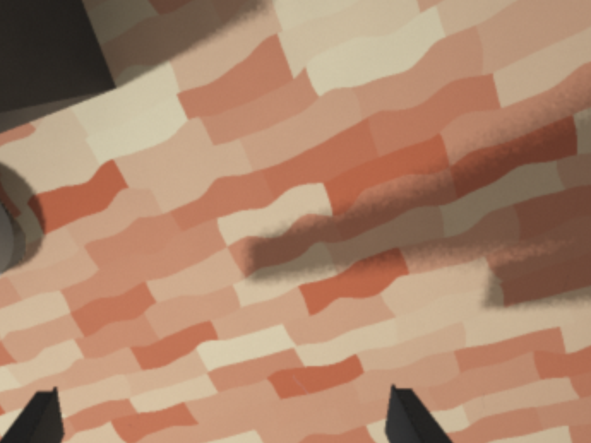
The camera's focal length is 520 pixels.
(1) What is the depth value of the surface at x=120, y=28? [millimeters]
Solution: 148
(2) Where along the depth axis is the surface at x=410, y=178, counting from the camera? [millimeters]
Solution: 157
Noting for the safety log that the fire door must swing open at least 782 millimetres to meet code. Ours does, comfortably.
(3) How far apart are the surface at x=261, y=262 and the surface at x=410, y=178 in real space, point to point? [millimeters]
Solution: 51
